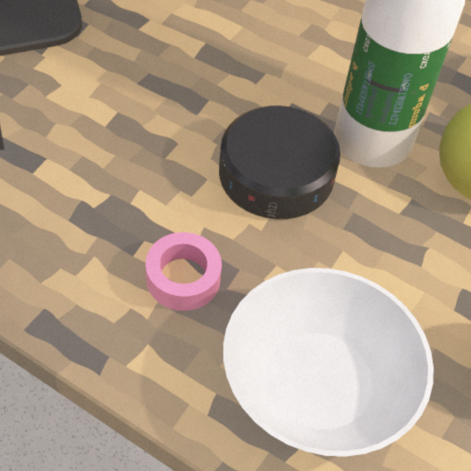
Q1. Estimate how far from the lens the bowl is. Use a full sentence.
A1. The z-distance from the camera to the bowl is 21.6 in.

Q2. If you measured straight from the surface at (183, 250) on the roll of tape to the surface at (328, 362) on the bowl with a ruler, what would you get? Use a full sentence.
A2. The vector from the surface at (183, 250) on the roll of tape to the surface at (328, 362) on the bowl has a length of 4.8 in.

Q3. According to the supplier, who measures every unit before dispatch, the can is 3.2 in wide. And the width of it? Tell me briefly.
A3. For the can, the width is 3.2 in.

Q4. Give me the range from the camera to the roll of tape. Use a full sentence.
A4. In camera coordinates, the roll of tape has a depth of 23.2 in.

